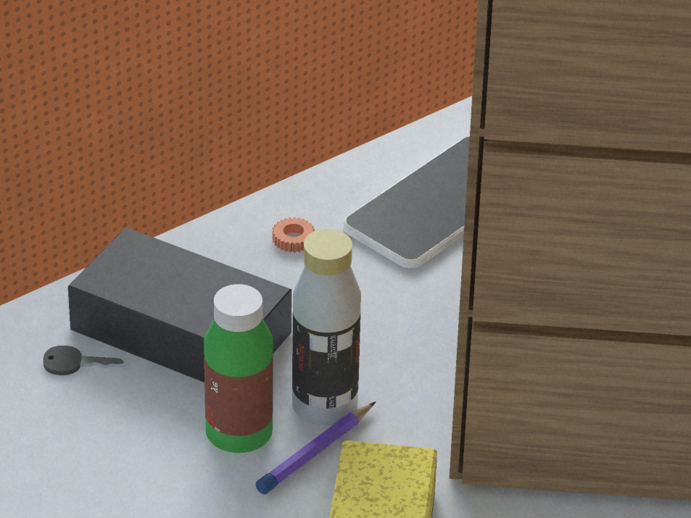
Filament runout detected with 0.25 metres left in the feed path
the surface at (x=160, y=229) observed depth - 2.48 metres.
